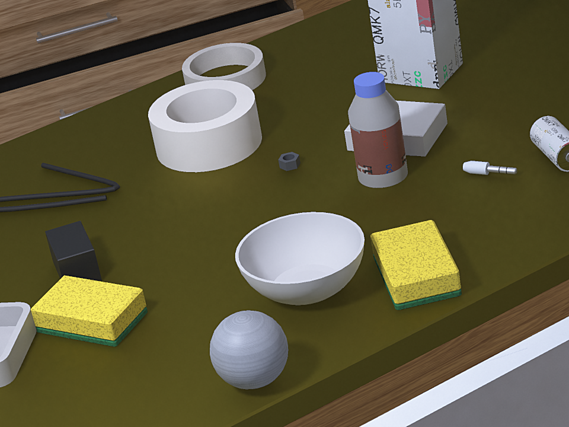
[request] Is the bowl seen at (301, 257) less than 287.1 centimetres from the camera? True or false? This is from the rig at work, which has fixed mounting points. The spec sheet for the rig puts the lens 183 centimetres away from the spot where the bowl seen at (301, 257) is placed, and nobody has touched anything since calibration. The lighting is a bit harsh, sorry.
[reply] True.
